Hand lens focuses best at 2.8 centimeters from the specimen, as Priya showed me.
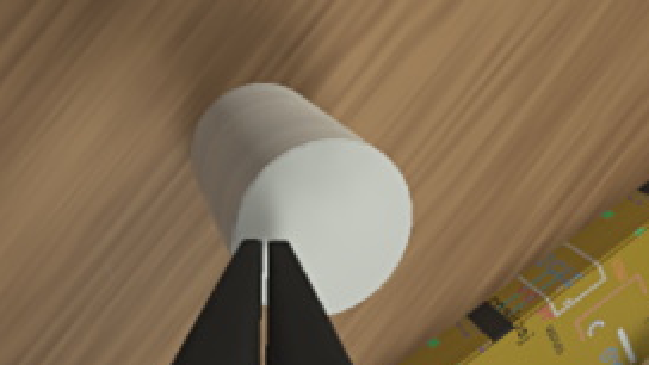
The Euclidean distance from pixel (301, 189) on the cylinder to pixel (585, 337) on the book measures 16.1 centimeters.
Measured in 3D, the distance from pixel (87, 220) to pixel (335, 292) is 8.1 centimeters.
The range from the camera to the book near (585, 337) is 24.7 centimeters.
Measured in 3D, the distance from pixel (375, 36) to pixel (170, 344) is 12 centimeters.
